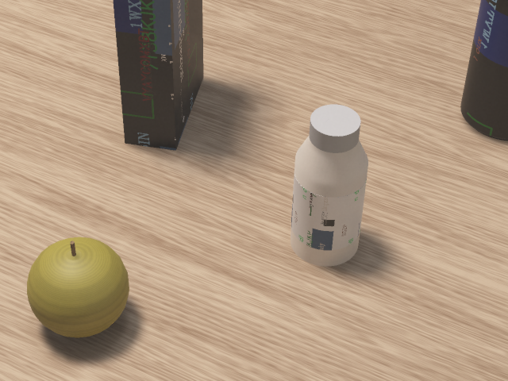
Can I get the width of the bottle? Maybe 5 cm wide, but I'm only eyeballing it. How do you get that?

Depth ≈ 65.6 cm
Edge pixels: (294, 182), (364, 188)
Size in pixels = √((364 - 294)² + (188 - 182)²) = 70 px
Focal length ≈ 1070 px
Actual size = depth × size in pixels / focal length = 65.6 × 70 / 1070 = 4.3 cm
